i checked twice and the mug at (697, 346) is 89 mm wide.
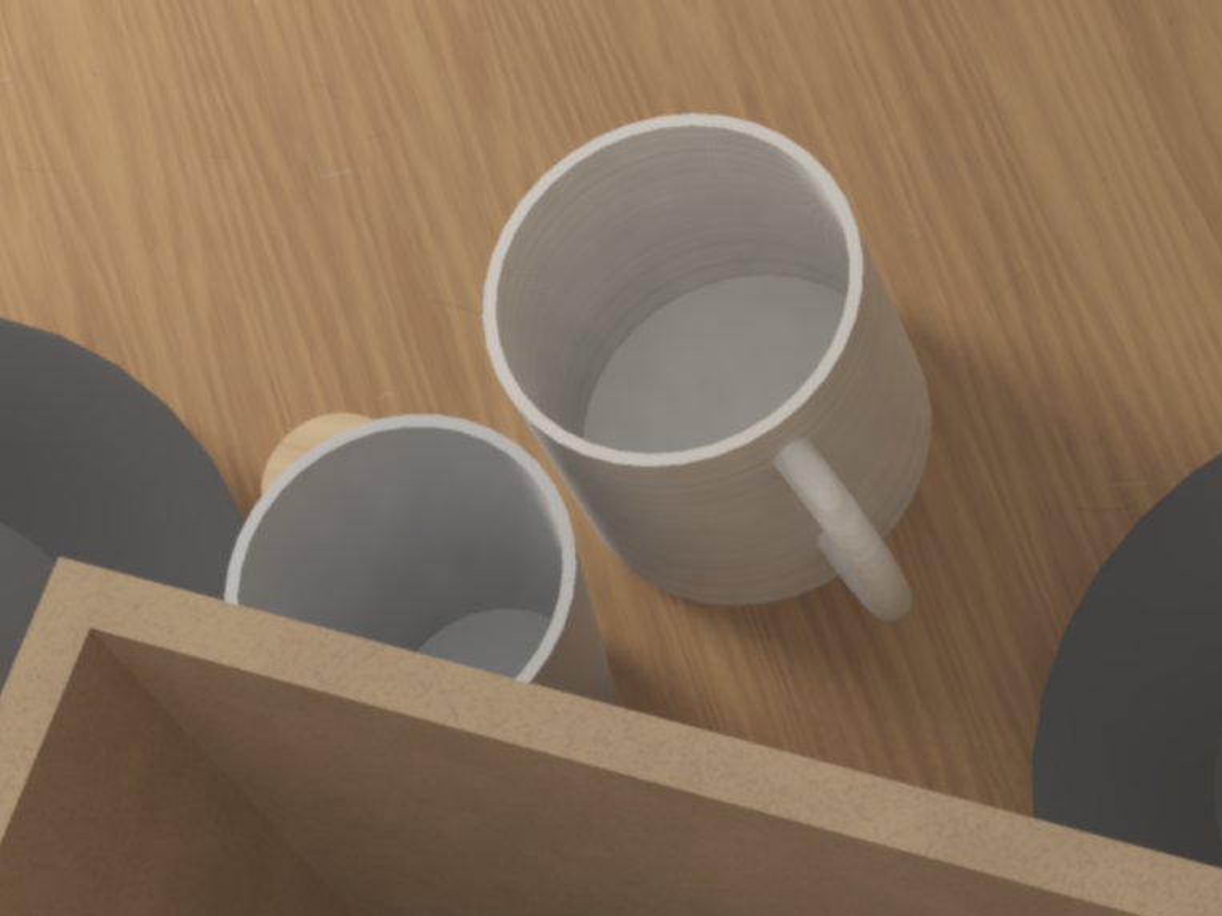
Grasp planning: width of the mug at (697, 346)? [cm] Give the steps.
Real span = 8.9 cm, as given
Answer: 8.9 cm
